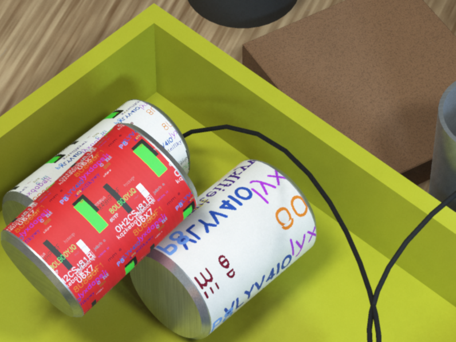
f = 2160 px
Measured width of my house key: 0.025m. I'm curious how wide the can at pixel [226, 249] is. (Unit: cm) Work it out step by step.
Depth: about 140.7 cm
Endpoints: (192, 211), (260, 290)
Span in pixels = sqrt((260 - 192)^2 + (290 - 211)^2) = 104 px
Actual span = depth * span in pixels / focal length = 140.7 * 104 / 2160 = 6.8 cm
